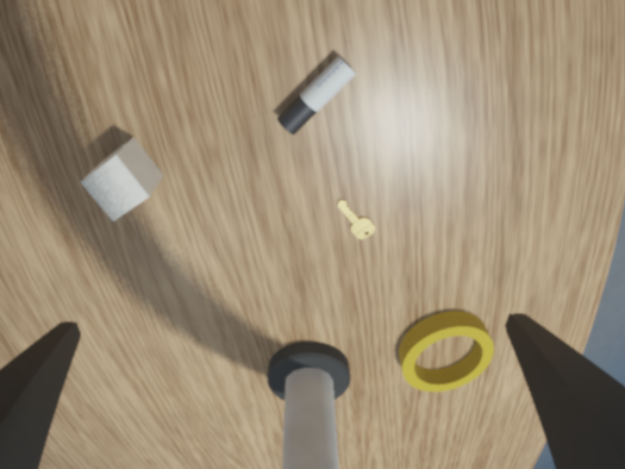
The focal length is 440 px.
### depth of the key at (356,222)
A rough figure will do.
The z-distance from the camera to the key at (356,222) is 37 centimeters.

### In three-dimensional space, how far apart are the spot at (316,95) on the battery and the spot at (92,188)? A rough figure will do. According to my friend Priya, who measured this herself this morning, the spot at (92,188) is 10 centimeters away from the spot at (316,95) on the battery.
The 3D distance between the spot at (316,95) on the battery and the spot at (92,188) comes to 10 centimeters.

